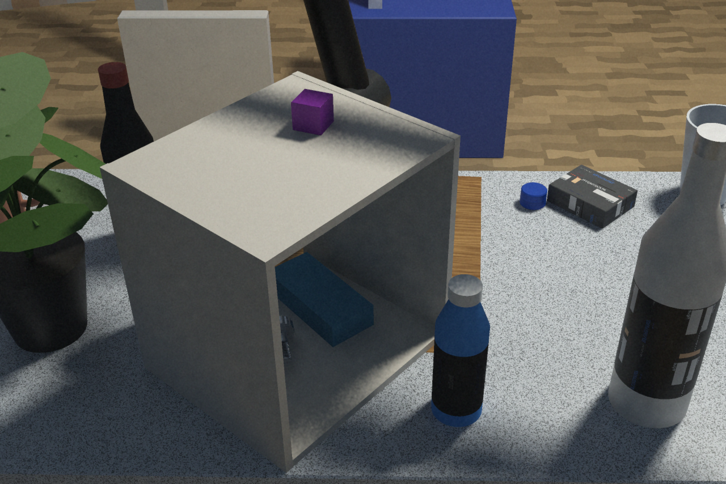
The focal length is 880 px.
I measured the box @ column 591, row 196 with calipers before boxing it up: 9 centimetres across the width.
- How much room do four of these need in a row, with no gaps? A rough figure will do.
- Going by the figure you gave, it's 36 centimetres.
